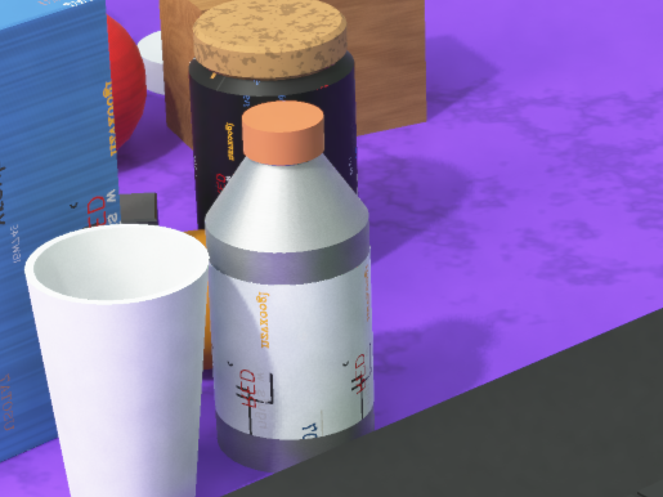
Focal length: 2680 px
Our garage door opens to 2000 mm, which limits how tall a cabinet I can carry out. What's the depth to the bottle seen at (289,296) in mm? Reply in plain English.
Around 983 mm.
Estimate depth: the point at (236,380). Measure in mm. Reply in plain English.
1007 mm or so.
